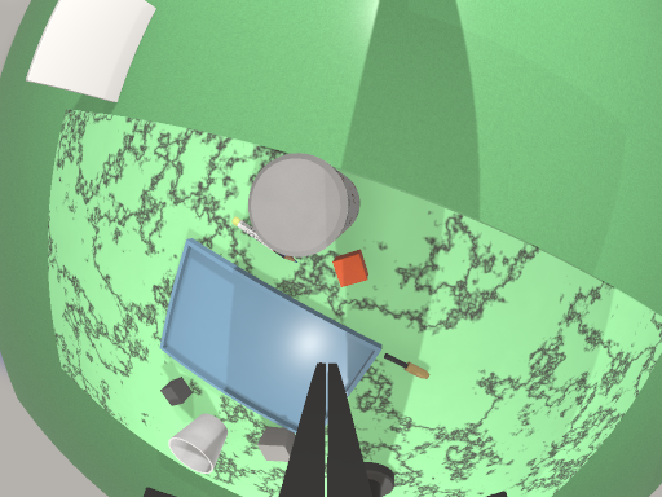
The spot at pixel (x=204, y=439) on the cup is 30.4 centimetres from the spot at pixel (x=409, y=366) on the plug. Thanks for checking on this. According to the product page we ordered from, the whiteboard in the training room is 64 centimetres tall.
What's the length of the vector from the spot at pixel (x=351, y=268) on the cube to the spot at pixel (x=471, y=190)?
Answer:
approx. 72.4 centimetres
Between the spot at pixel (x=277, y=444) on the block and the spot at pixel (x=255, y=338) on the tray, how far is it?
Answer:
approx. 15.5 centimetres
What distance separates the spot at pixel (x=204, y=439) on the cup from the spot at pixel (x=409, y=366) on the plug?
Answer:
30.4 centimetres
